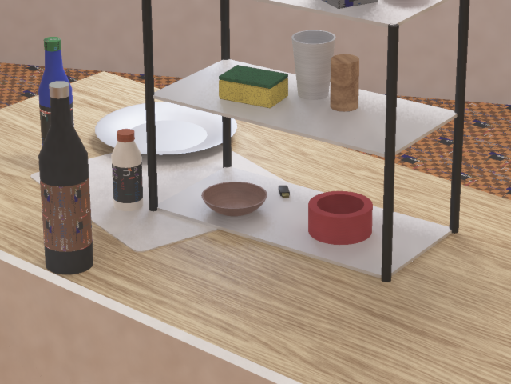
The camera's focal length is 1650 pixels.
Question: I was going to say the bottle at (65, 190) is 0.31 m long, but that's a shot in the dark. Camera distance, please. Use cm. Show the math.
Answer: Real span: about 30.7 cm
Edges: (58, 81), (70, 274)
Apparent span = sqrt((70 - 58)^2 + (274 - 81)^2) = 193 px
Distance from the camera = focal length * real span / apparent span = 1650 * 30.7 / 193 = 262.5 cm
